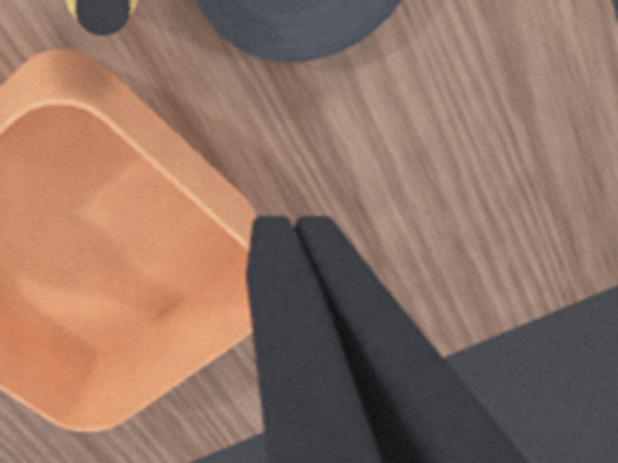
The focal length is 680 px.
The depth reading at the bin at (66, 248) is 53.3cm.
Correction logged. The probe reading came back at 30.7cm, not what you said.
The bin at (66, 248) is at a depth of 30.7cm.
